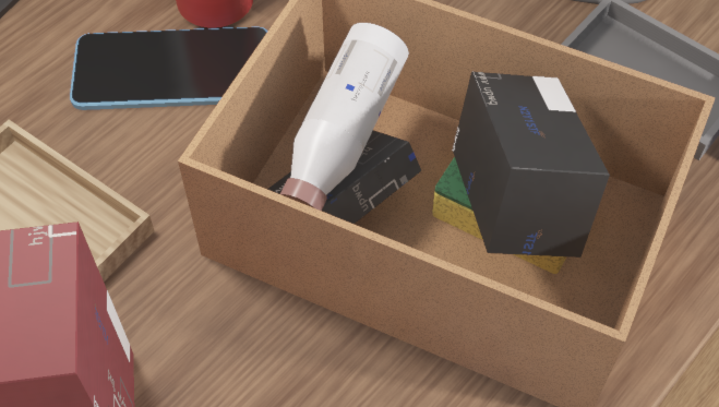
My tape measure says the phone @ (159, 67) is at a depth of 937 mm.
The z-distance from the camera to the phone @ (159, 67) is 937 mm.
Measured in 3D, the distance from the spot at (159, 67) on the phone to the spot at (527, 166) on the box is 387 mm.
